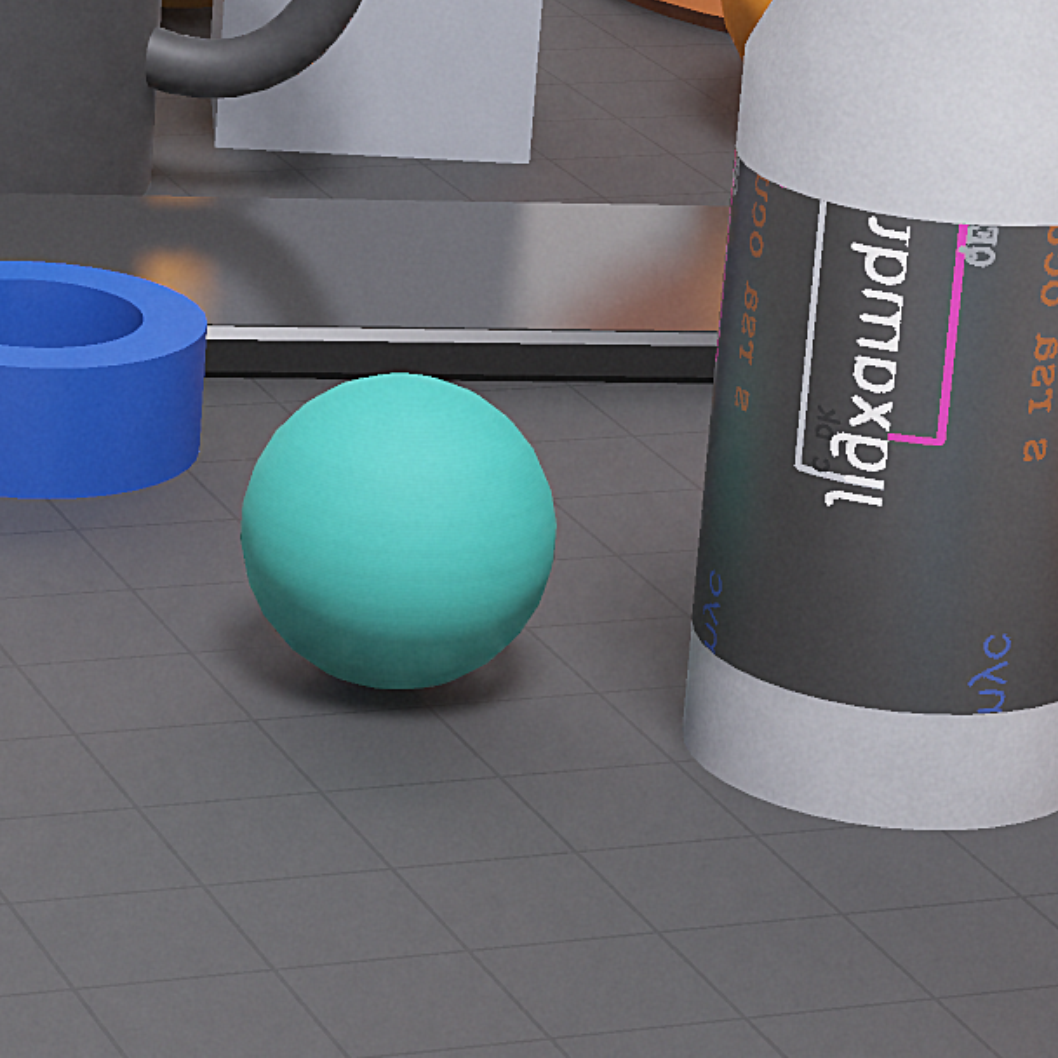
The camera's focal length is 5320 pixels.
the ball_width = 4cm.
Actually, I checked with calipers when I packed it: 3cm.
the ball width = 3cm.
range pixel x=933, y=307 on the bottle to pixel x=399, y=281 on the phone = 15cm.
